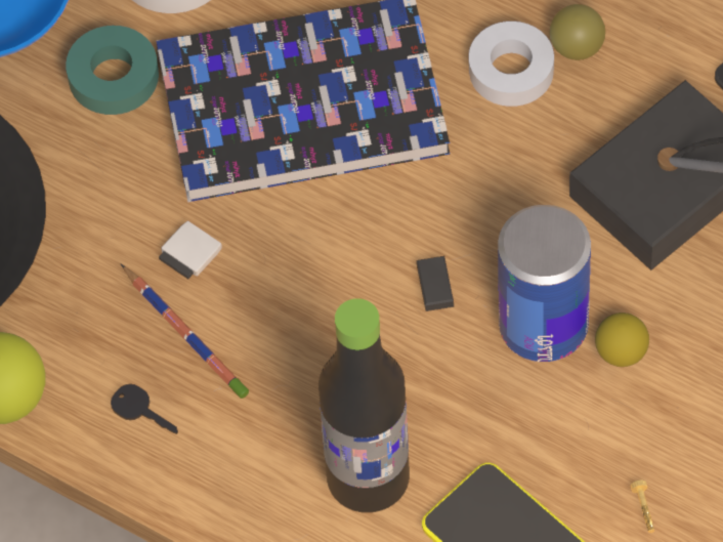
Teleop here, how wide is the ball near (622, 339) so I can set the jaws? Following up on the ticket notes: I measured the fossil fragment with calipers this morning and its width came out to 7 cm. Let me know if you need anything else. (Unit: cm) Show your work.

Depth ≈ 292.2 cm
Opposite edges: (595, 339), (648, 339)
Span in the image = 648 - 595 = 53 px
Focal length ≈ 4030 px
Physical span = depth × span in the image / focal length = 292.2 × 53 / 4030 = 3.8 cm
